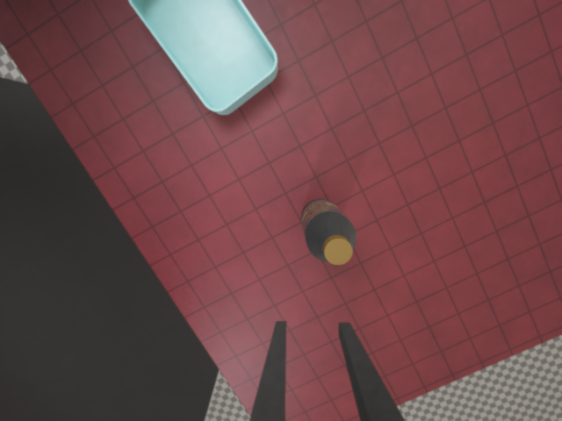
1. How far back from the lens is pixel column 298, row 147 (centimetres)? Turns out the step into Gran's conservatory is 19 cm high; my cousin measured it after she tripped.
45.7 cm
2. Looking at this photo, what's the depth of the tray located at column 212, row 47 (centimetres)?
42.6 cm
